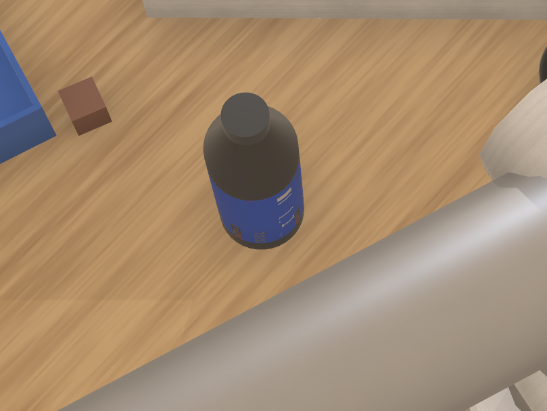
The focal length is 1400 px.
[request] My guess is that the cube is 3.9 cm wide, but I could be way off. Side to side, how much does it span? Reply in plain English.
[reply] Around 2.6 cm, I'd say.
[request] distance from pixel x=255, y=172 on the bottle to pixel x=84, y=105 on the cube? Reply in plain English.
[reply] roughly 19.5 cm
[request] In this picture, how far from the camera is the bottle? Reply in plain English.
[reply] Around 89.5 cm.
